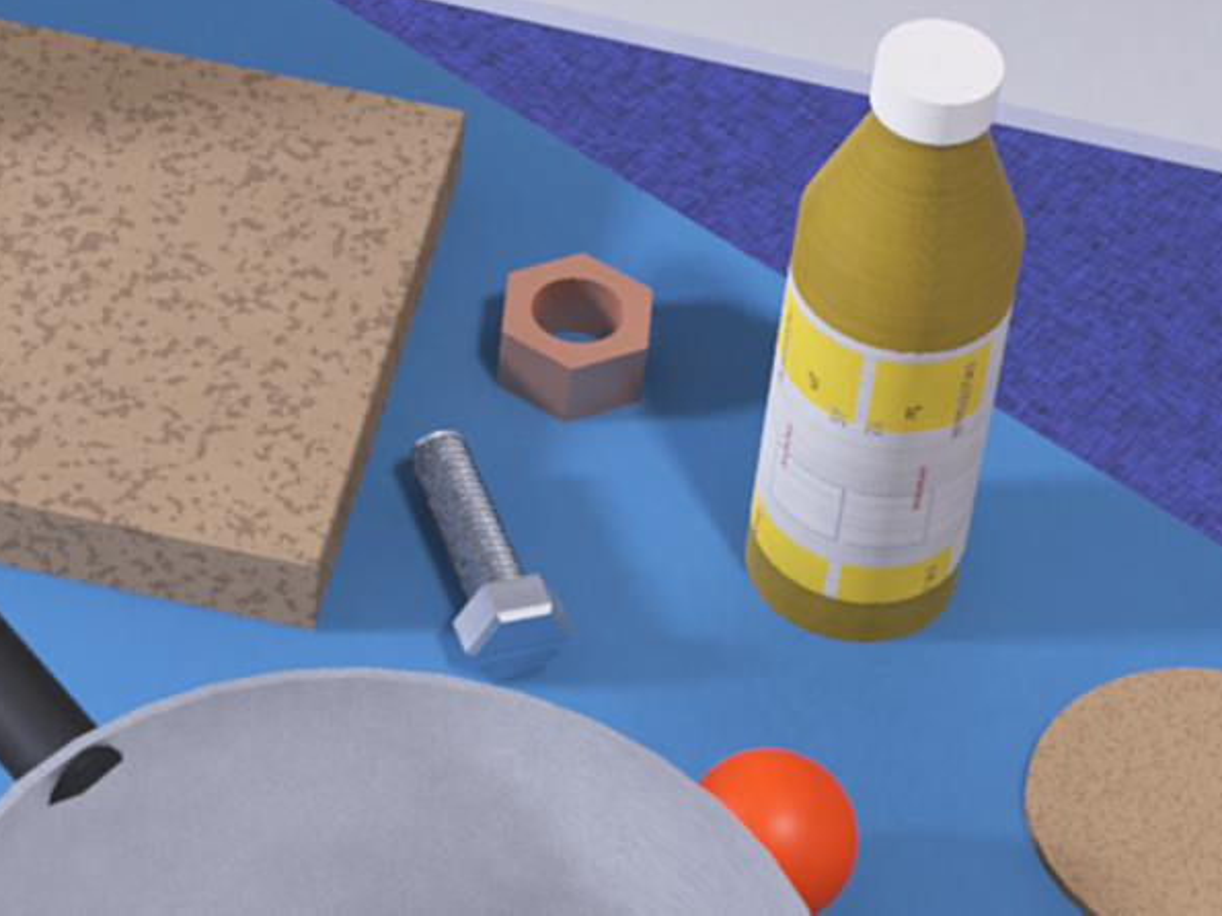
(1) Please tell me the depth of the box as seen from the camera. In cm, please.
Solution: That's 141 centimetres.
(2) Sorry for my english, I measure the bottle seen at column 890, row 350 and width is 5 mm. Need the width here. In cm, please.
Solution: I think there's been a mix-up: it looks like 5 centimetres, not 5 mm.
